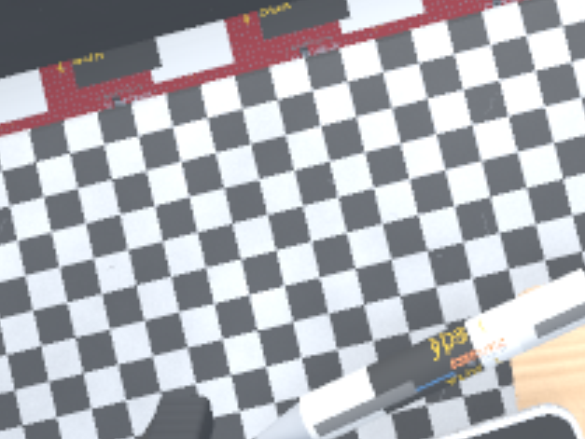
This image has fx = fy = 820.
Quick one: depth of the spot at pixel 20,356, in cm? around 29 cm
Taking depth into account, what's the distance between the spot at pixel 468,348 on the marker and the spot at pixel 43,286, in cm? around 14.3 cm
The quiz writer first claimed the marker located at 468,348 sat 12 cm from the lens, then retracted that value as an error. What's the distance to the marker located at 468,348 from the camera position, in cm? around 23.9 cm
